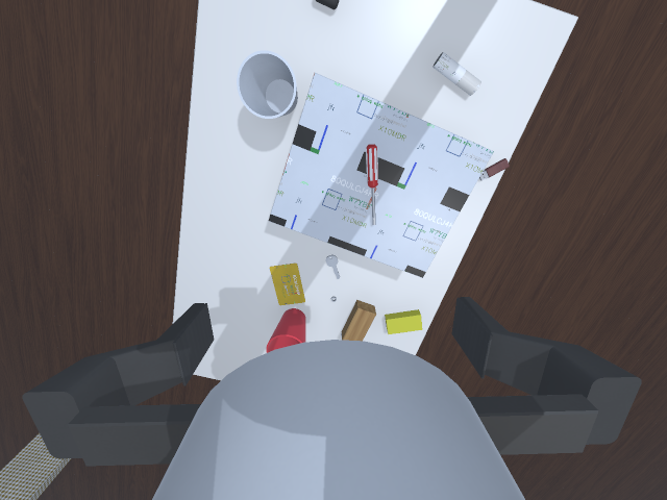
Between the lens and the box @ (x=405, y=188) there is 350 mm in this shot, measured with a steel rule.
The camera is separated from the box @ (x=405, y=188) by 350 mm.
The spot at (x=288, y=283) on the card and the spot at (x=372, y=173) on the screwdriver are 248 mm apart.
